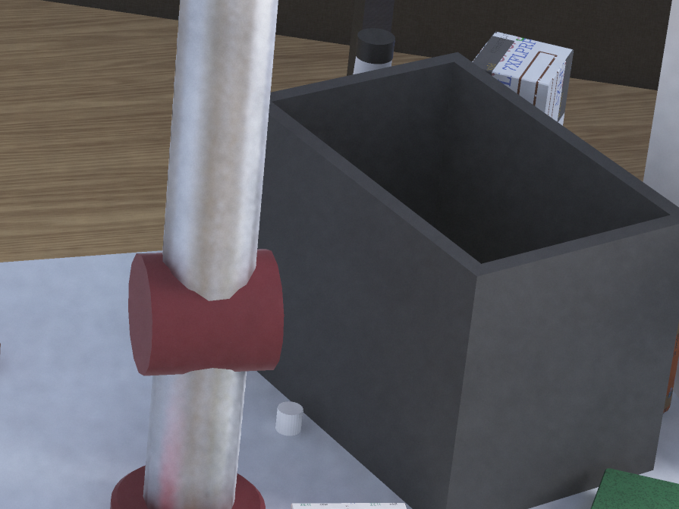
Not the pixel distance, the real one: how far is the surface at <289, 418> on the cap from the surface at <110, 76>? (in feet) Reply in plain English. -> In the real scene, the surface at <289, 418> on the cap and the surface at <110, 76> are separated by 8.4 ft, point to point.
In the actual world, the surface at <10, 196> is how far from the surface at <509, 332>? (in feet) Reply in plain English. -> Measured in 3D, the distance from the surface at <10, 196> to the surface at <509, 332> is 7.8 ft.
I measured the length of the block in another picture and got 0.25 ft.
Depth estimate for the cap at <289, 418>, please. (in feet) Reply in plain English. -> The range from the camera to the cap at <289, 418> is 8.2 ft.
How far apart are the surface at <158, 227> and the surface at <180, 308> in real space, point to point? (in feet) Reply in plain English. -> A string stretched from the surface at <158, 227> to the surface at <180, 308> would measure 7.8 ft.
